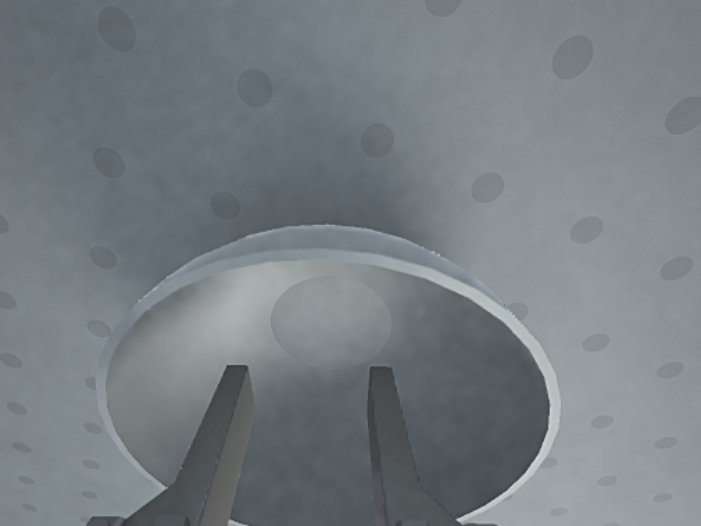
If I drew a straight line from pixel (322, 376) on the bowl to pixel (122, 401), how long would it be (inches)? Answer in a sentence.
The 3D distance between pixel (322, 376) on the bowl and pixel (122, 401) comes to 3.7 in.
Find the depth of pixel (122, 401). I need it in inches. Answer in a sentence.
The camera is separated from pixel (122, 401) by 4.5 in.
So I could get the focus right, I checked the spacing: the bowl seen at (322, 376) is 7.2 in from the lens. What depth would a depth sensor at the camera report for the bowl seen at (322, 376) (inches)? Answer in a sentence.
The bowl seen at (322, 376) is at a depth of 7.2 in.
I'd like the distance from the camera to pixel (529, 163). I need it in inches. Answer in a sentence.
Seen from the camera, pixel (529, 163) lies at a depth of 5.1 in.
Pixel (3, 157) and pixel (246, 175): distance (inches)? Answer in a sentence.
A straight line from pixel (3, 157) to pixel (246, 175) would be 3.9 in long.
